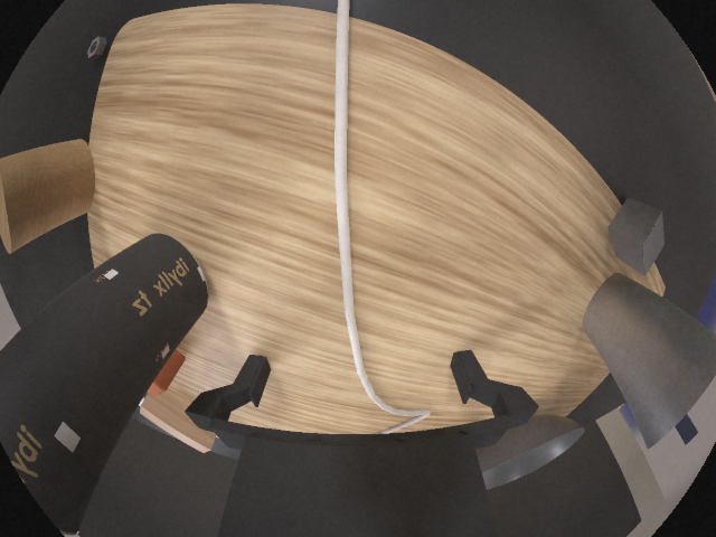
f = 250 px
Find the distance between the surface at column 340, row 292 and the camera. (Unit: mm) 113
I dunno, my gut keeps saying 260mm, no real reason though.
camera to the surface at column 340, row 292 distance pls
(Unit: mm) 113
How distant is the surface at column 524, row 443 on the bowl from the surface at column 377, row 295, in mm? 183
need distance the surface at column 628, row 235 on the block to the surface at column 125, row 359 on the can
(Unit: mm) 234
